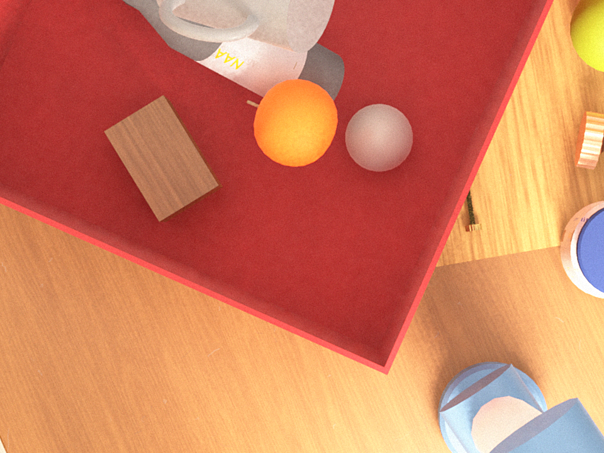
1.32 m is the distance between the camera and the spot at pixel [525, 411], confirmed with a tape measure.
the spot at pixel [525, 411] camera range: 1.32 m
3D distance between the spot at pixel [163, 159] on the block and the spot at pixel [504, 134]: 0.28 m
